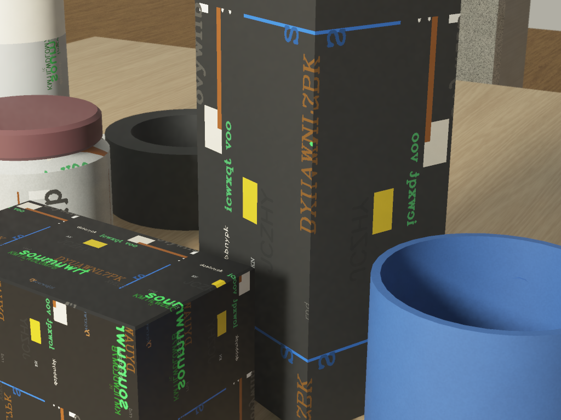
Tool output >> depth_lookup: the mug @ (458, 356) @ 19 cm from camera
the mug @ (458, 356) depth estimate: 19 cm.
